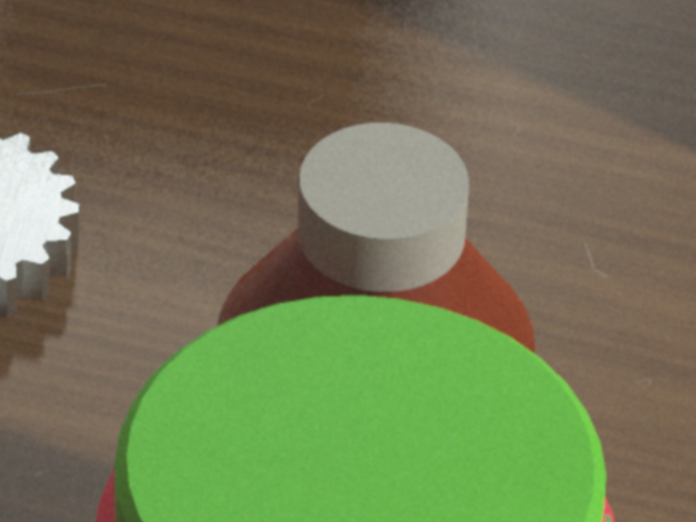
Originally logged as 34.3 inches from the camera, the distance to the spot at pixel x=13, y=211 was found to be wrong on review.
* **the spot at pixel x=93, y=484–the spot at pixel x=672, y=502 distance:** 4.6 inches
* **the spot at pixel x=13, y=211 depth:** 40.3 inches
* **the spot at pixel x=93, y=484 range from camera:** 38.7 inches
